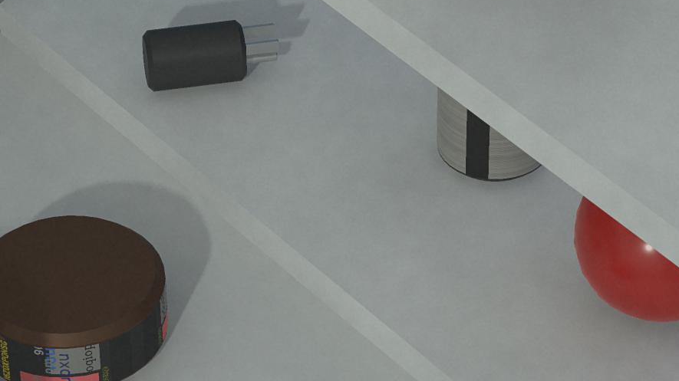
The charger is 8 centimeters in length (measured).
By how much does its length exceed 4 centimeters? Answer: 4 centimeters
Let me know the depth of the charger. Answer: 192 centimeters
